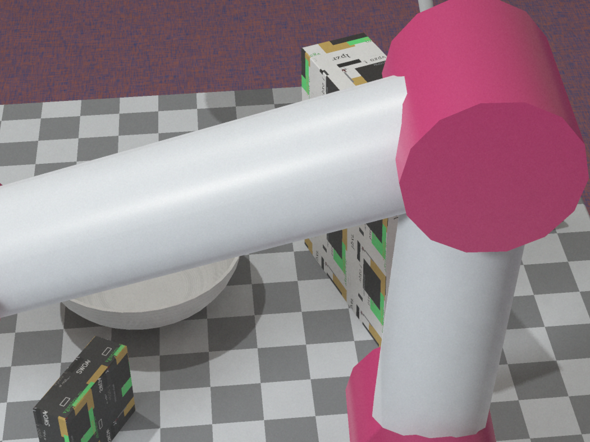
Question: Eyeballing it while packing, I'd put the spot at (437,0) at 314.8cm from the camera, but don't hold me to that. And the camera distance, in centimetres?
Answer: 315.9

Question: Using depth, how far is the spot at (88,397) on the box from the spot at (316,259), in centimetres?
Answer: 29.2

